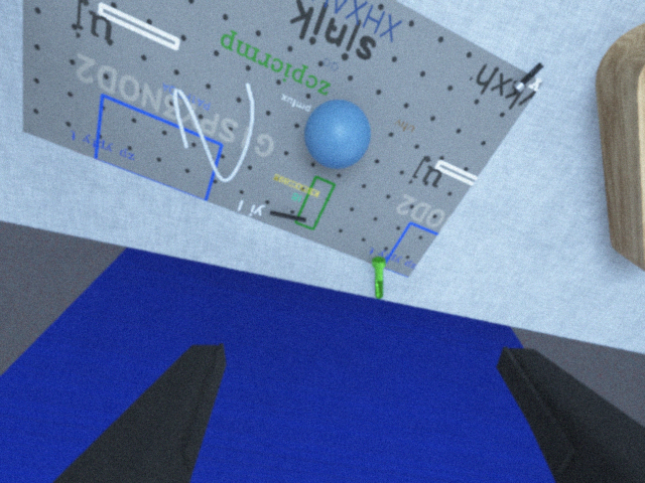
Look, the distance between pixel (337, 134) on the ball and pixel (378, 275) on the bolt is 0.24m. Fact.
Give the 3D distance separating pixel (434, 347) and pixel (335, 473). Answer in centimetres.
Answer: 56.9
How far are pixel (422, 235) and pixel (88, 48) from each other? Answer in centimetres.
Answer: 47.9
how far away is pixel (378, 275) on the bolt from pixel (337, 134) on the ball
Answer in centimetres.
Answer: 24
